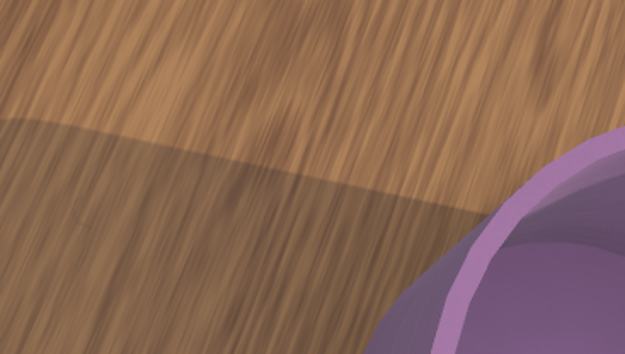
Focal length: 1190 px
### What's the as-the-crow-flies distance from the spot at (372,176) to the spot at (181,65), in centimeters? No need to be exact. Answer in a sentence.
The straight-line distance between the spot at (372,176) and the spot at (181,65) is 5 cm.

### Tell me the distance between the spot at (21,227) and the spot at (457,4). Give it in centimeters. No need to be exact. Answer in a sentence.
Measured point to point, the spot at (21,227) and the spot at (457,4) are 10 cm apart.

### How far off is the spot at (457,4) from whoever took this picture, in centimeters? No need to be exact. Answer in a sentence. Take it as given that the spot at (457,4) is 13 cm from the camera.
The distance between the lens and the spot at (457,4) is 13 cm.

